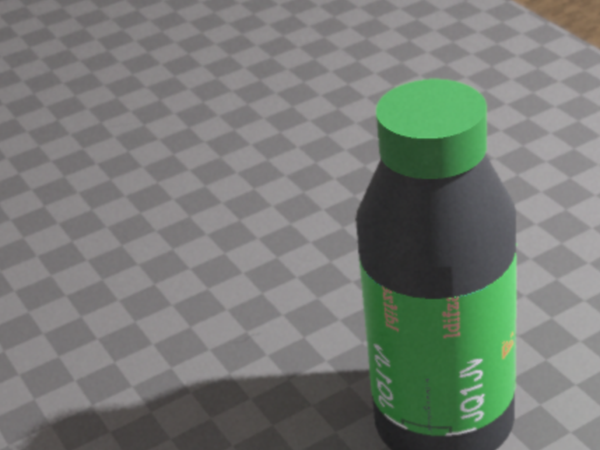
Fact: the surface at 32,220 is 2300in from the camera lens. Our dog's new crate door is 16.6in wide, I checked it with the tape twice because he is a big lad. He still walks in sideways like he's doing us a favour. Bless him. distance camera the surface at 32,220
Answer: That 2300in doesn't fit this picture. I'd estimate 20.3in.
